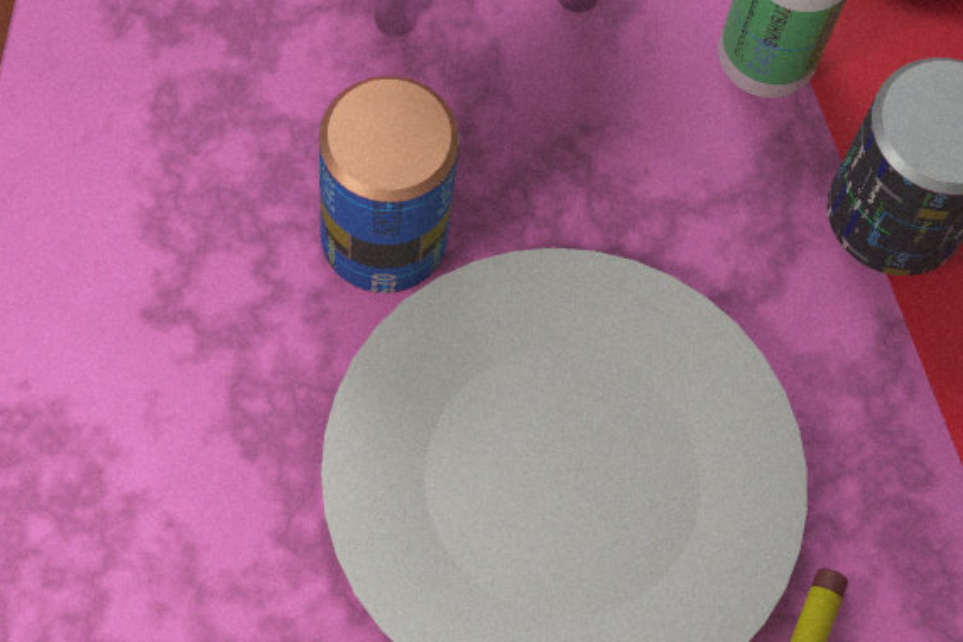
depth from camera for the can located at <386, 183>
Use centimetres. About 97.5 cm from the camera.
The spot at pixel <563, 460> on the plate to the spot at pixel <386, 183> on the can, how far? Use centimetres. Estimated: 17.7 cm.
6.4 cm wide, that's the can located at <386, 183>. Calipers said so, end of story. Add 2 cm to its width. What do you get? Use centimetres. That comes to 8.4 cm.
